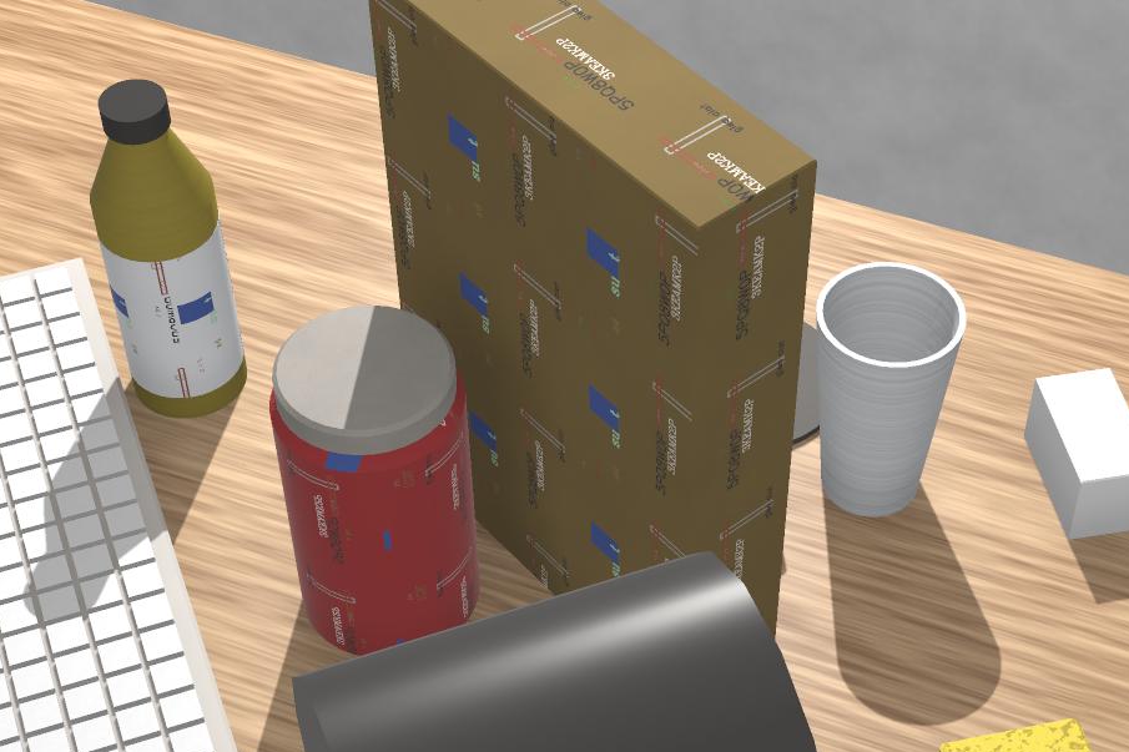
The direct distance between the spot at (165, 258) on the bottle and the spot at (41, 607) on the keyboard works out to 16.8 cm.
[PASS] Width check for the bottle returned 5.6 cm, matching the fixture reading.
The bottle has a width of 5.6 cm.
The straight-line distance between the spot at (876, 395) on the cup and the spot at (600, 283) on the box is 19.3 cm.
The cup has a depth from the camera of 97.9 cm.
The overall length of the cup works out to 12.2 cm.
